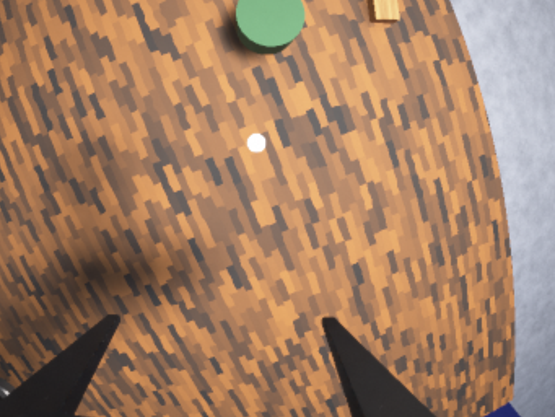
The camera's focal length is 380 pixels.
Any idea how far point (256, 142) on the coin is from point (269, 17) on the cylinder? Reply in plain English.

It's about 5.1 inches.

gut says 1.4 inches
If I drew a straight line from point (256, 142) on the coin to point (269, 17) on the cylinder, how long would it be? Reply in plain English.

5.1 inches

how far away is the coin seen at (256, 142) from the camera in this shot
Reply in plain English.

Estimated at 15.1 inches.

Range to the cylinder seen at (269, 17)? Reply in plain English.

The cylinder seen at (269, 17) sits about 12 inches away.

